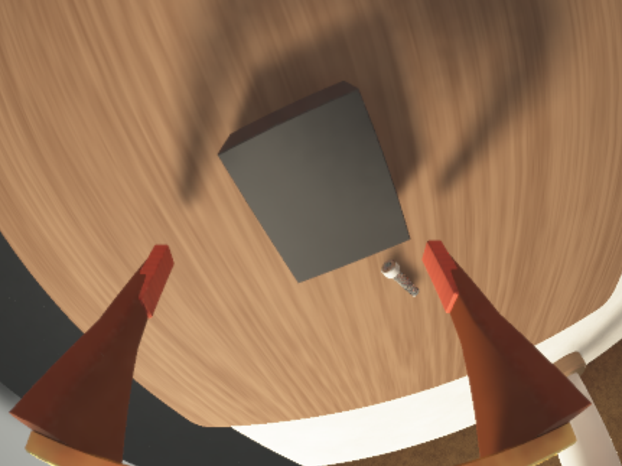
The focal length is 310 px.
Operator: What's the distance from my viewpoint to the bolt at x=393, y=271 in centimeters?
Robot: 13.1 centimetres.
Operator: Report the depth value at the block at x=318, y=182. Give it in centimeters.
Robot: 8.8 centimetres.
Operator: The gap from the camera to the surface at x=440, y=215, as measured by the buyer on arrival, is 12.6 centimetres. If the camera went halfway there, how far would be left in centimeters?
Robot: 6.3 centimetres.
